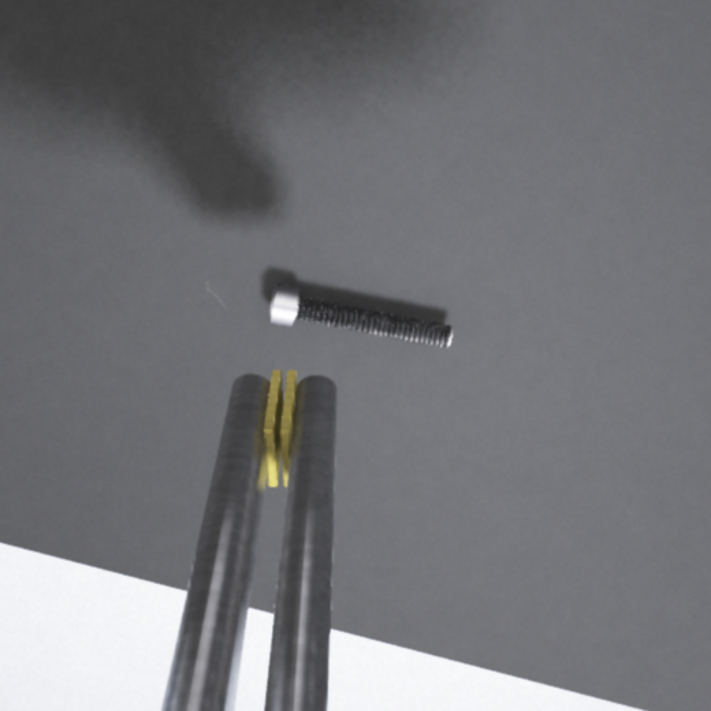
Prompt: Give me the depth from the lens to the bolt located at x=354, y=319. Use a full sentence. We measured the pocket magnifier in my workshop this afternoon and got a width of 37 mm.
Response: The scene depth at the bolt located at x=354, y=319 is 150 mm.

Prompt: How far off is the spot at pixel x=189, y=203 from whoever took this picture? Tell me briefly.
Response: The depth of the spot at pixel x=189, y=203 is 139 mm.

